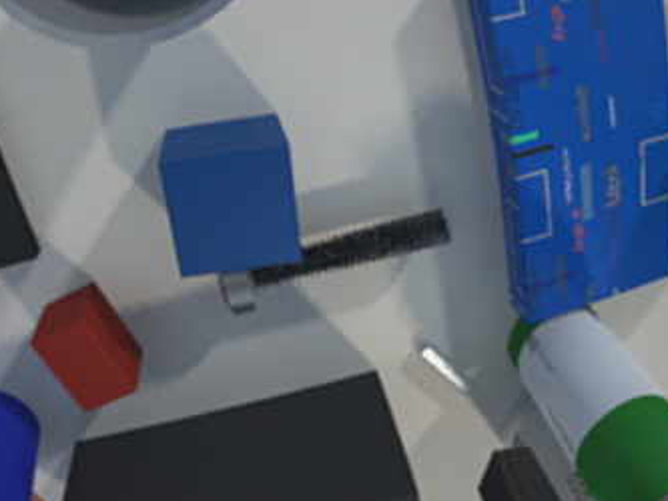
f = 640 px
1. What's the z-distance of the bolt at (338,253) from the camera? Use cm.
25.6 centimeters
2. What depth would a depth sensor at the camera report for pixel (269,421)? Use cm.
29.1 centimeters
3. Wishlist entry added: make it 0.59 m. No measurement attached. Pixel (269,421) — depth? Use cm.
29.1 centimeters
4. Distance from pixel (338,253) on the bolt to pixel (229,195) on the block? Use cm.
6.1 centimeters
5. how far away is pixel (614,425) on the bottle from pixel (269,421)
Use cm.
15.4 centimeters
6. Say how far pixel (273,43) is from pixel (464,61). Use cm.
7.7 centimeters
